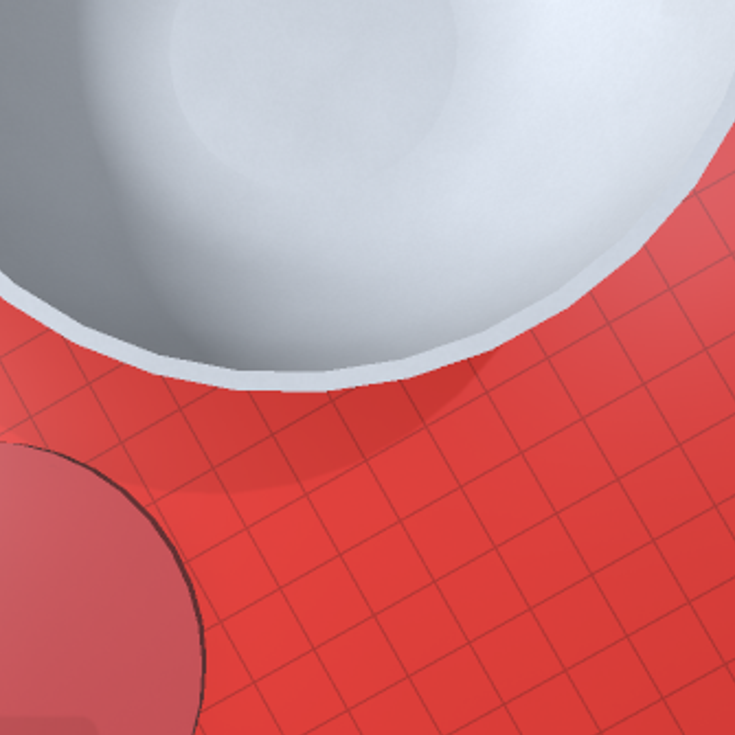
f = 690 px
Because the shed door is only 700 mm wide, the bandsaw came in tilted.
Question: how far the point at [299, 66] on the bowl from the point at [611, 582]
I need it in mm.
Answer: 126 mm.

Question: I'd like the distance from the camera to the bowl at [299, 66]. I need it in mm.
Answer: 151 mm.

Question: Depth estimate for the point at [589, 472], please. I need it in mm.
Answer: 145 mm.

